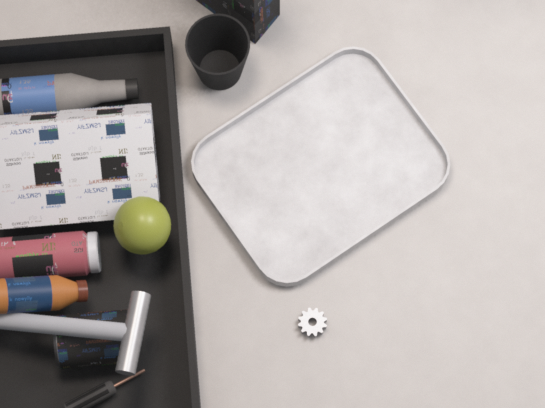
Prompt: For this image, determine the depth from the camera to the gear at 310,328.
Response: 2.65 meters or so.

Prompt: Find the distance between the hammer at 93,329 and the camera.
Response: 2.55 meters or so.

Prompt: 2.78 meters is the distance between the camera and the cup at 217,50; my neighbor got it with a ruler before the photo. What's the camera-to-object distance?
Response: It's 2.78 meters away.

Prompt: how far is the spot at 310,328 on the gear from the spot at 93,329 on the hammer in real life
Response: 0.31 meters

